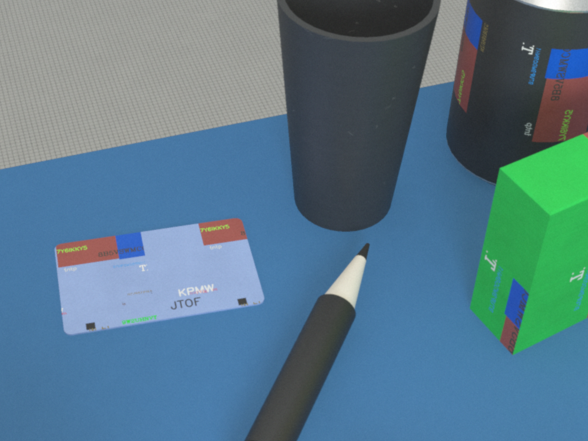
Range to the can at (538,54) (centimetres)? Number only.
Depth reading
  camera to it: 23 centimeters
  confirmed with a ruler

23

